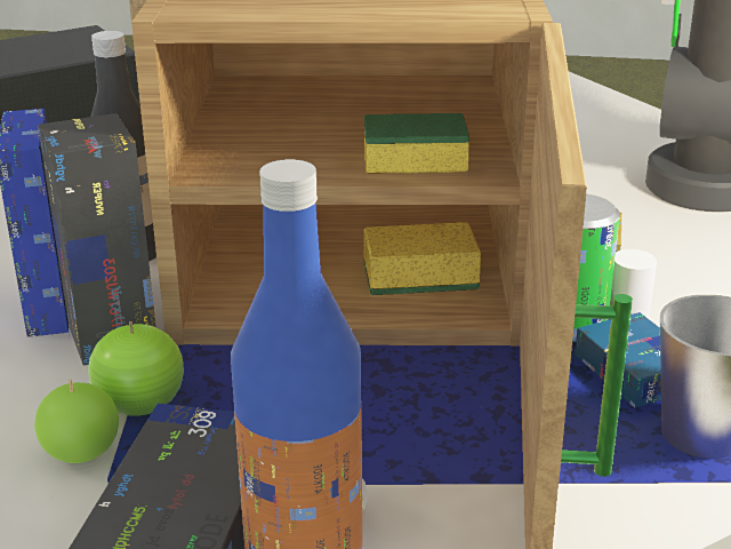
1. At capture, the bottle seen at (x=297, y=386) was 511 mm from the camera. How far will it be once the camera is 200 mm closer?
311 mm
